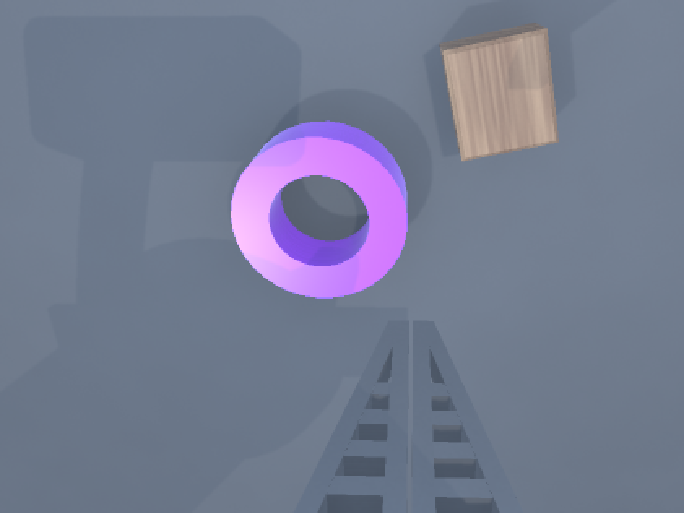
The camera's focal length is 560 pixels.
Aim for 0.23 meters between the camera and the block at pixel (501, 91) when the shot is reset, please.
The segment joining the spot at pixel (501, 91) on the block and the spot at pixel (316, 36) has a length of 0.06 meters.
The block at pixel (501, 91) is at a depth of 0.15 meters.
